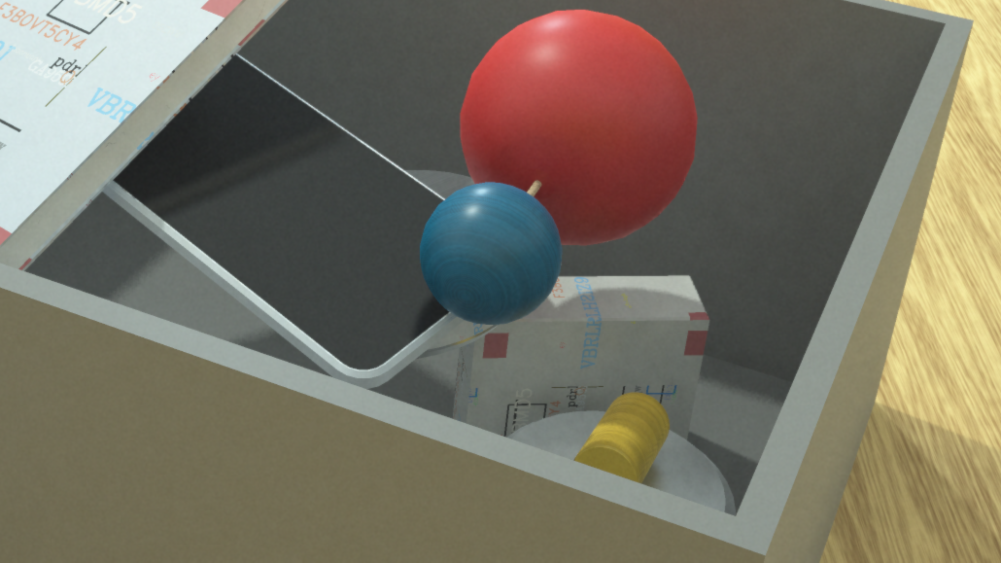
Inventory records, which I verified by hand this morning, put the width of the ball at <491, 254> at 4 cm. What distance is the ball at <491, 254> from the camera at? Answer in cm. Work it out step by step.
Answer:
True size ~ 4.0 cm (as stated)
Edge pixels: (440, 203), (541, 304)
Size in pixels = sqrt((541 - 440)**2 + (304 - 203)**2) = 143 px
Focal length ~ 1620 px
Distance from the camera = focal length * true size / size in pixels = 1620 * 4.0 / 143 = 45.3 cm
